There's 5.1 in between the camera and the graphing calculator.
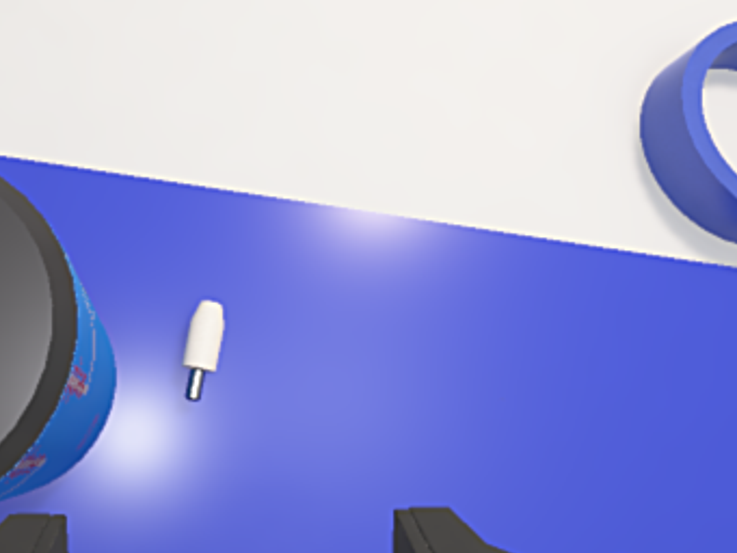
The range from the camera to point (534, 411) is 10.1 in.
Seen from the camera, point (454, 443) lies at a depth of 9.6 in.
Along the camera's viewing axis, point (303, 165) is 10.1 in out.
